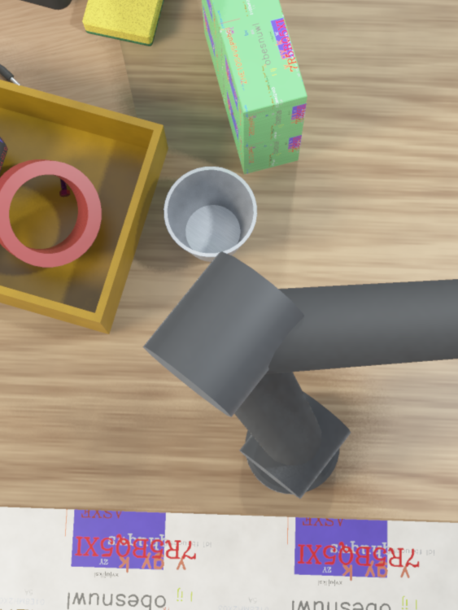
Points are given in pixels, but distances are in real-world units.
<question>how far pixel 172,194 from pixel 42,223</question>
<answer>~15.7 cm</answer>
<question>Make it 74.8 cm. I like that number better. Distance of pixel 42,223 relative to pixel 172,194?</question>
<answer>~15.7 cm</answer>
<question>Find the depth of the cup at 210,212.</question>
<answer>~121.1 cm</answer>
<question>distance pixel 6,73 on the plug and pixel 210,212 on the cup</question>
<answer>~25.7 cm</answer>
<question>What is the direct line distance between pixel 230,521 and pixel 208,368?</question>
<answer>~115.2 cm</answer>
